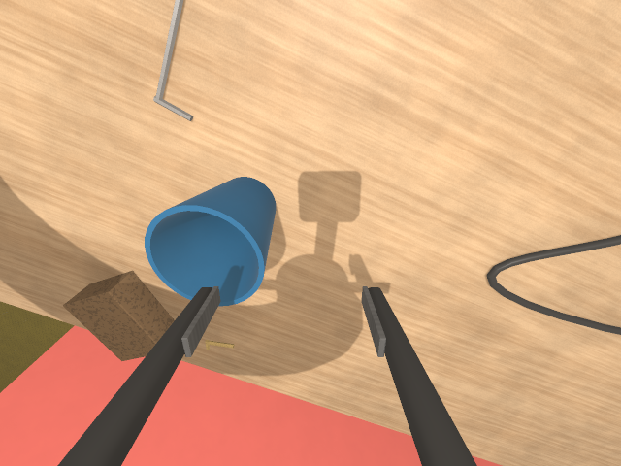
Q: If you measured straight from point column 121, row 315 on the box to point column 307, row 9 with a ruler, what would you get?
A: approximately 11 inches
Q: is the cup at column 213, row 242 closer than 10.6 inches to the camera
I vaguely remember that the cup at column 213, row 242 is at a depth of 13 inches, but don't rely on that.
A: yes
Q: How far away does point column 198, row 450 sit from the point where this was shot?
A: approximately 18.5 inches
